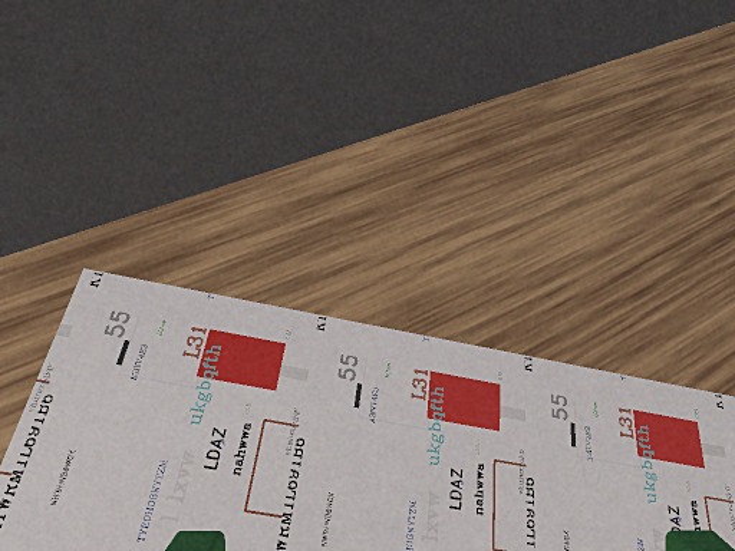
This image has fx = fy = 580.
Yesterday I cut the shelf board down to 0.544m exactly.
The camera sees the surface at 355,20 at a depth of 1.279m.
